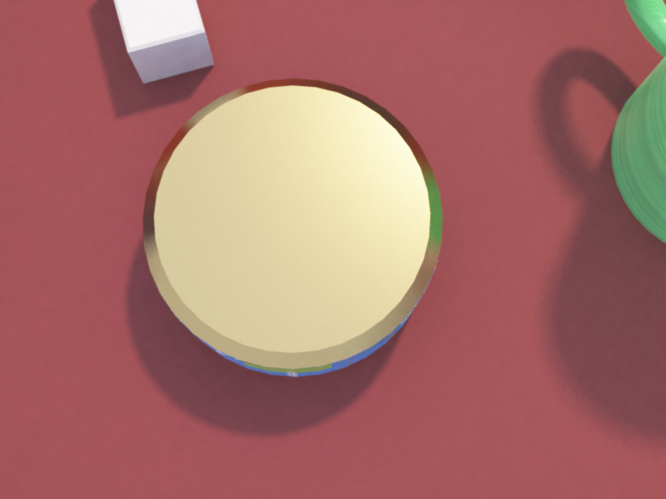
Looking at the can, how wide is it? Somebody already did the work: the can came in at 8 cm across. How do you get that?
Physical span = 8.0 cm (as stated)
Answer: 8.0 cm
